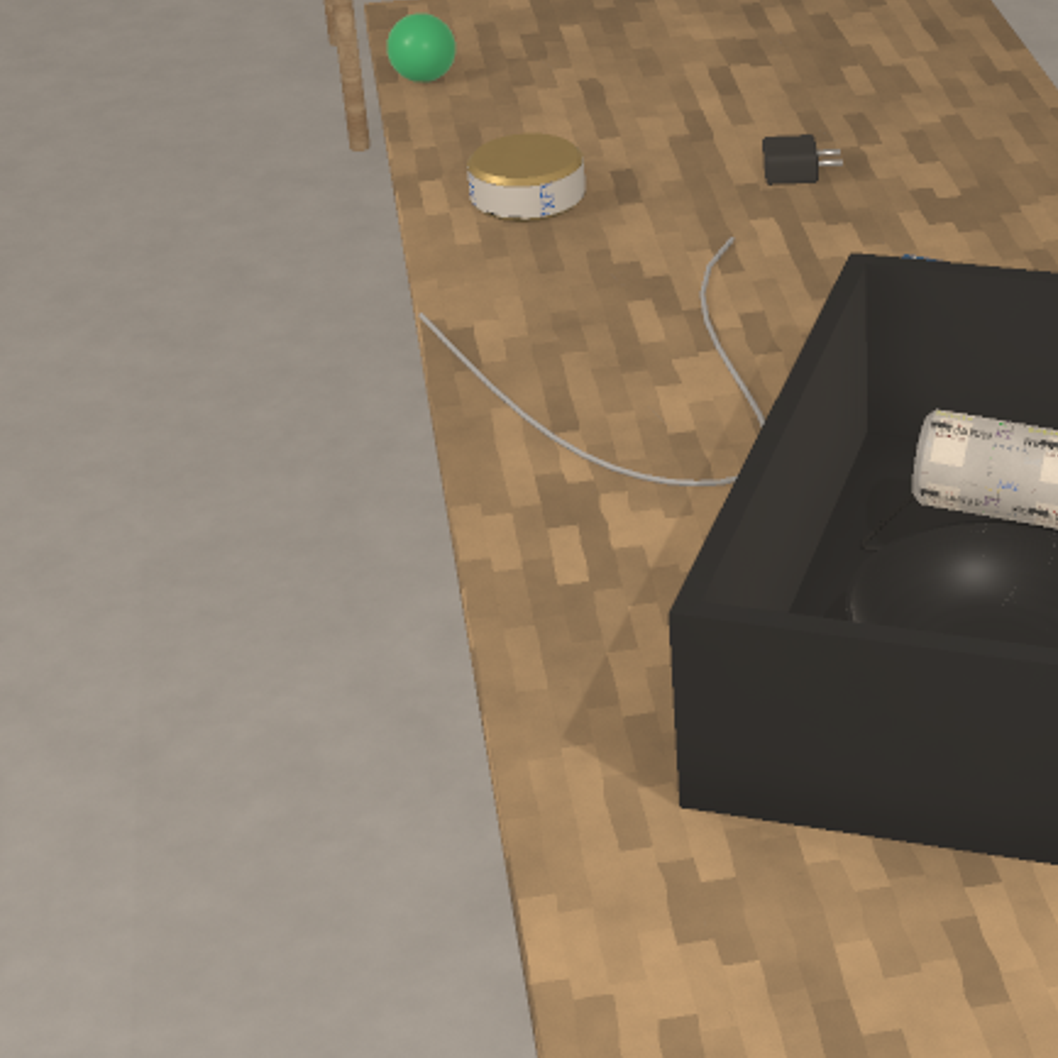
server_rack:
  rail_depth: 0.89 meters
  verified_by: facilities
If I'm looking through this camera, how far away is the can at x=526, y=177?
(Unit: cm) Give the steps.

True size ≈ 8.1 cm
Edge pixels: (470, 178), (582, 178)
Apparent size = 582 − 470 = 112 px
Focal length ≈ 2480 px
Depth = focal length × true size ÷ apparent size = 2480 × 8.1 ÷ 112 = 179.4 cm
